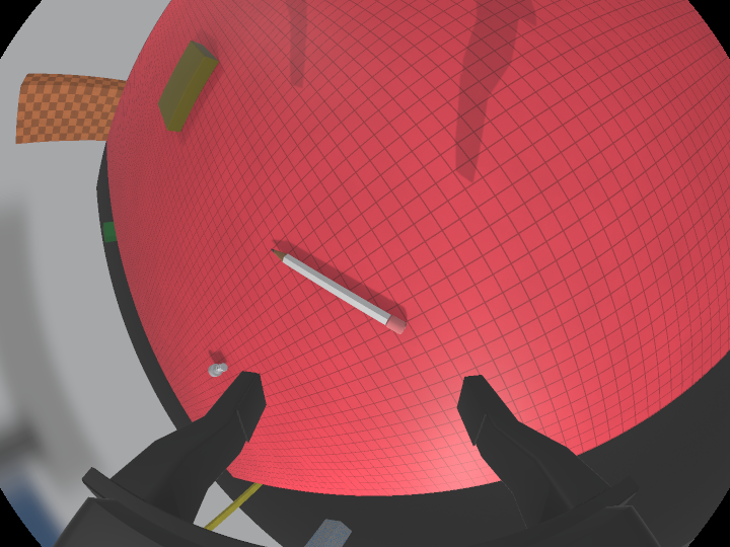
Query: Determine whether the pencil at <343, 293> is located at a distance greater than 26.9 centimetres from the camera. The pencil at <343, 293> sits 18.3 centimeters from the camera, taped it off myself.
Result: No.
